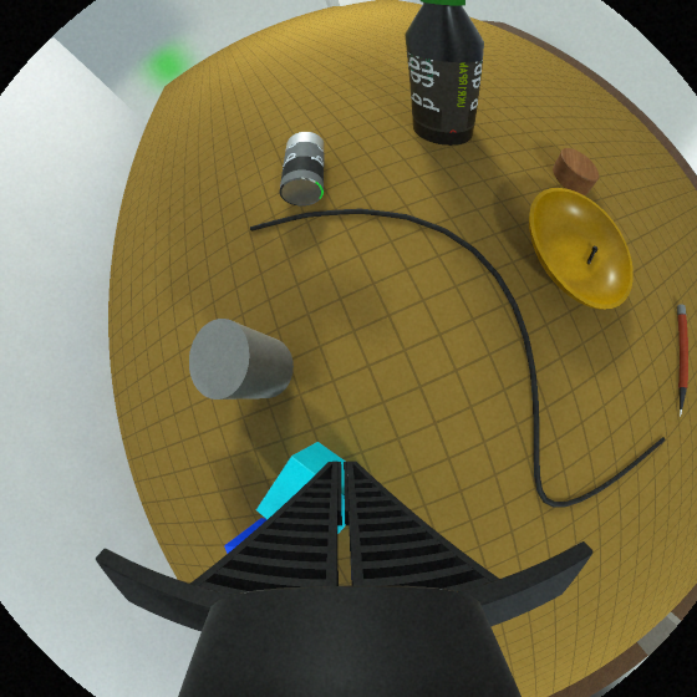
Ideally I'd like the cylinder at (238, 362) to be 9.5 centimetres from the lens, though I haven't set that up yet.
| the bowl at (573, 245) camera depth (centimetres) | 13.8 |
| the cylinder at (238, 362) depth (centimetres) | 12.2 |
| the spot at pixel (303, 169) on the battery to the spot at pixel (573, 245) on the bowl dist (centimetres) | 20.5 |
